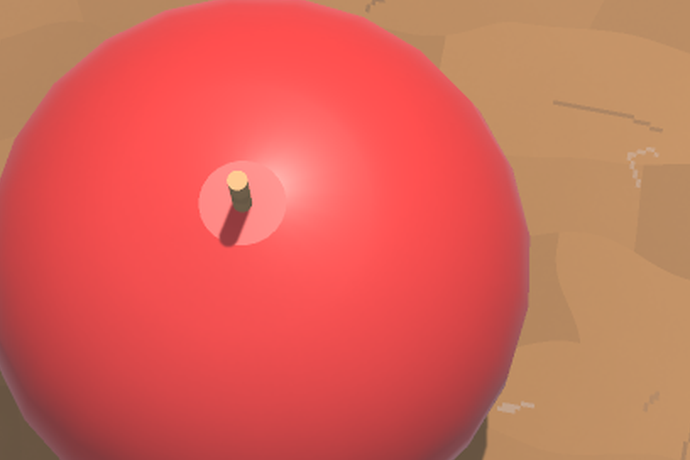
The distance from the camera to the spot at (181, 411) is 275 mm.
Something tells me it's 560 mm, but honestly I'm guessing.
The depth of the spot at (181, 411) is 275 mm.
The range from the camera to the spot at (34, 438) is 338 mm.
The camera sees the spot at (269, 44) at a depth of 285 mm.
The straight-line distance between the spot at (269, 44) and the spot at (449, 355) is 47 mm.
